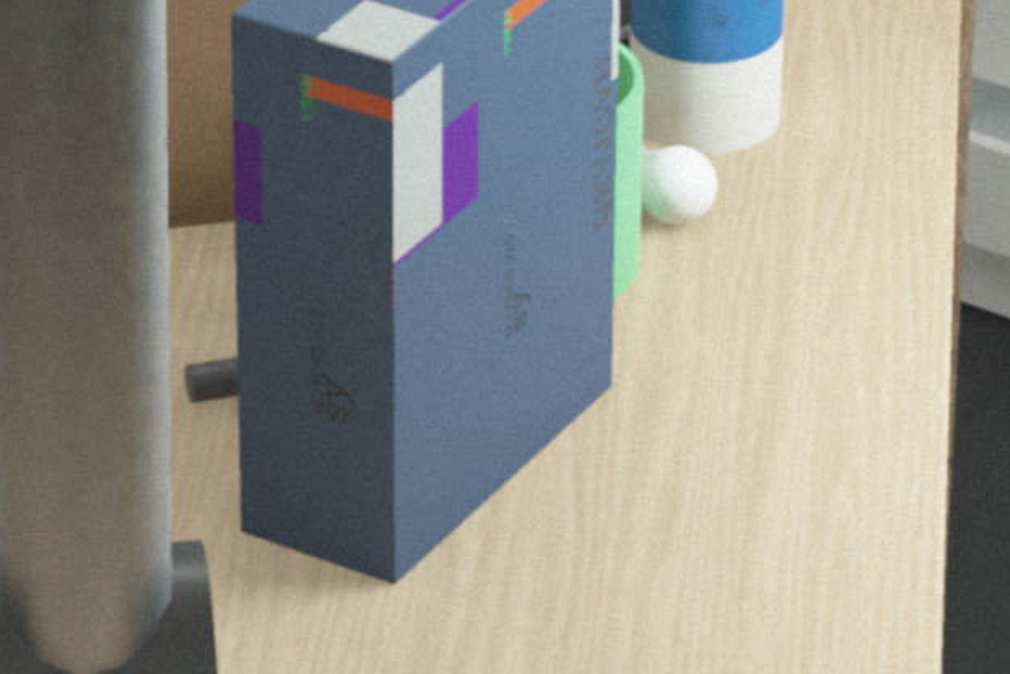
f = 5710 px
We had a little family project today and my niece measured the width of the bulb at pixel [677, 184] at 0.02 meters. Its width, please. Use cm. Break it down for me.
True size = 2.0 cm, as given
So the width is 2.0 cm.
